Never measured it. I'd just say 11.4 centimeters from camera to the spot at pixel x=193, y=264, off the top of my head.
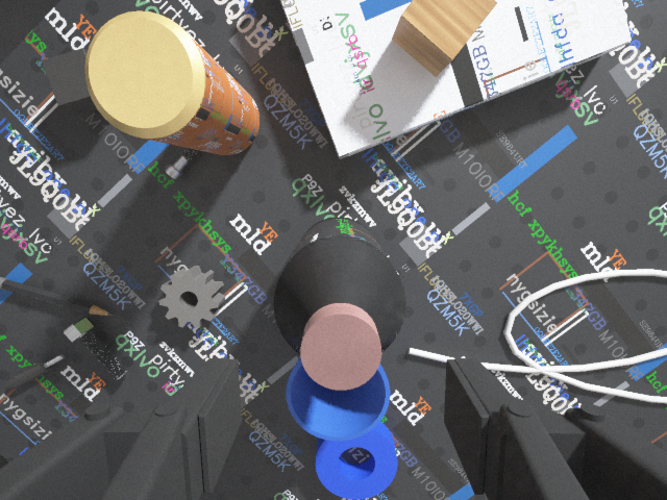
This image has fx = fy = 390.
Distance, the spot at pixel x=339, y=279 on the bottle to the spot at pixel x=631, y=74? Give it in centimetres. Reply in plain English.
A string stretched from the spot at pixel x=339, y=279 on the bottle to the spot at pixel x=631, y=74 would measure 29 centimeters.
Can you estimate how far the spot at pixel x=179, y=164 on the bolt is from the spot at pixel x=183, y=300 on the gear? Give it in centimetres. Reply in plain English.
The straight-line distance between the spot at pixel x=183, y=300 on the gear and the spot at pixel x=179, y=164 on the bolt is 10.7 centimeters.
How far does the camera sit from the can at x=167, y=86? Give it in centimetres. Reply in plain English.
The camera is separated from the can at x=167, y=86 by 17 centimeters.
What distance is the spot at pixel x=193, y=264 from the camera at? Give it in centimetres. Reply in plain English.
The camera sees the spot at pixel x=193, y=264 at a depth of 32.1 centimeters.
